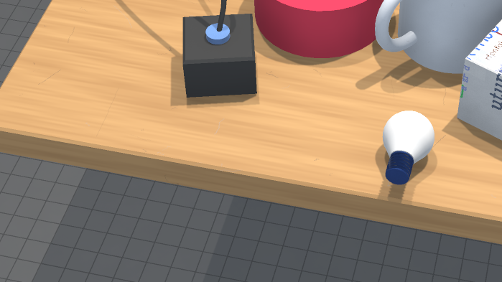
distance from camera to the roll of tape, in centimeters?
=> 83.7 cm.
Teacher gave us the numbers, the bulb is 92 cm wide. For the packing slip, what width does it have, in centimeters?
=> About 3.1 cm, going by the photo. Is 92 cm a typo?
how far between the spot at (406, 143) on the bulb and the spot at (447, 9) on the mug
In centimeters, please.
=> 11 cm.
